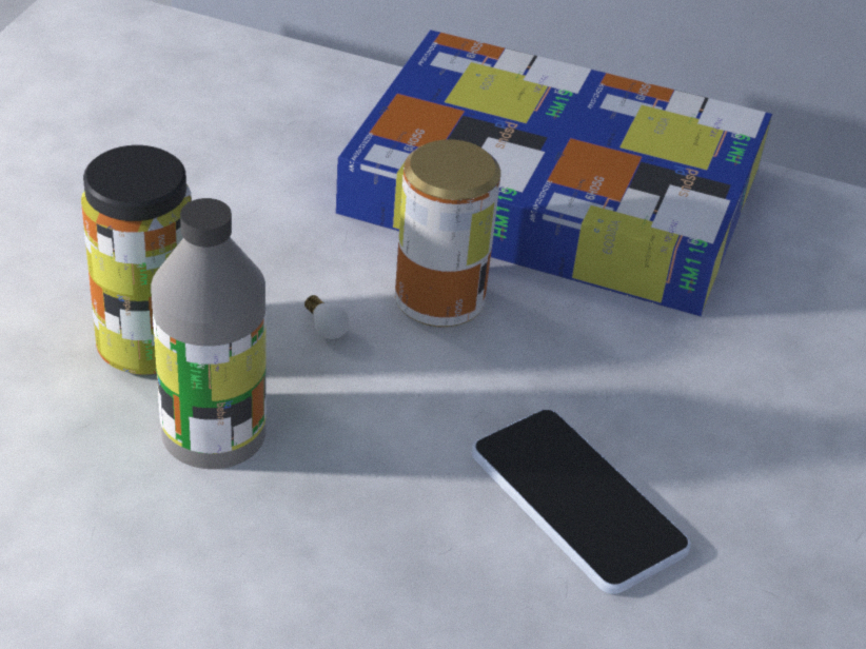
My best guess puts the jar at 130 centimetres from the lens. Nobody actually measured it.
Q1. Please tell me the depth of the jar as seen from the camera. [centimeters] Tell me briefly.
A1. The distance from the camera to the jar is 100.5 centimetres.

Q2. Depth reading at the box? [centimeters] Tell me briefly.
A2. The box has a depth from the camera of 119 centimetres.

